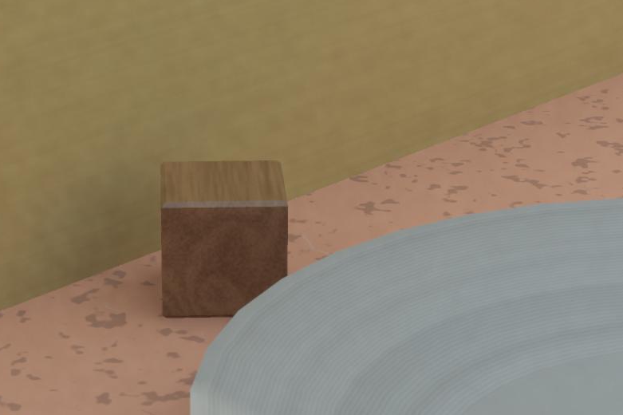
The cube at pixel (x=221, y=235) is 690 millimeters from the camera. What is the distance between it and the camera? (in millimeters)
Using the given value, 690 millimeters.
